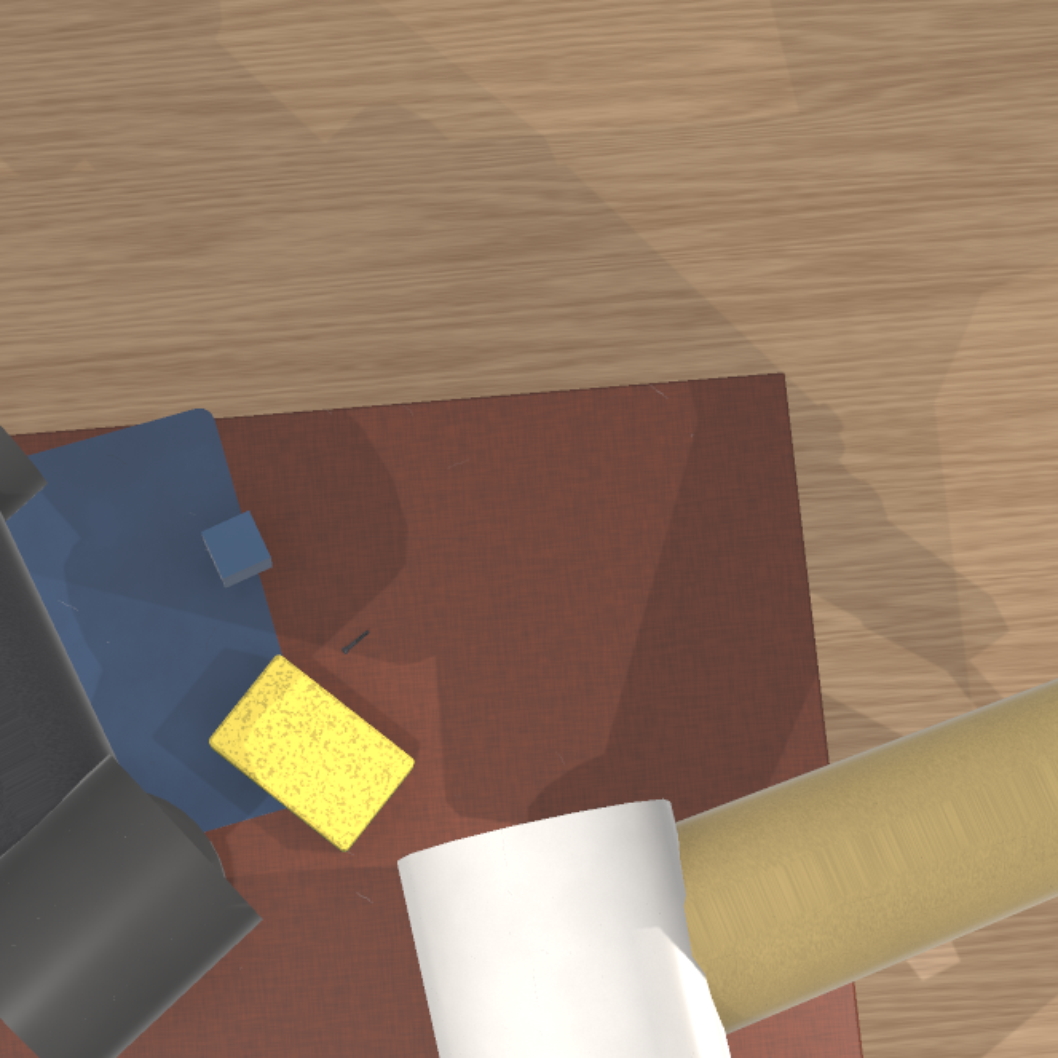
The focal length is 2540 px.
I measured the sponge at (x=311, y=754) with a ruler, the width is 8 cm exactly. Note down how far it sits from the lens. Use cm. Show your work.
Physical size = 8.0 cm, as given
Endpoints: (275, 799), (347, 707)
Size in pixels = √((347 − 275)² + (799 − 707)²) = 117 px
Depth = focal length × physical size / size in pixels = 2540 × 8.0 / 117 = 173.7 cm
